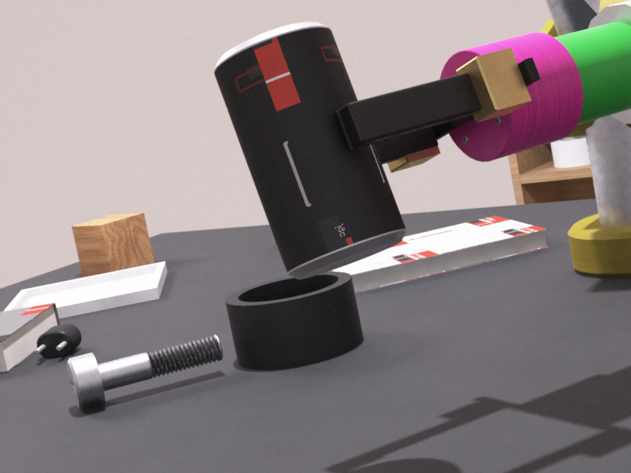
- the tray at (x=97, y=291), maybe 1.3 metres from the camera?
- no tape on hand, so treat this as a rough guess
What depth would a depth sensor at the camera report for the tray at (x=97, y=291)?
1.478 metres.
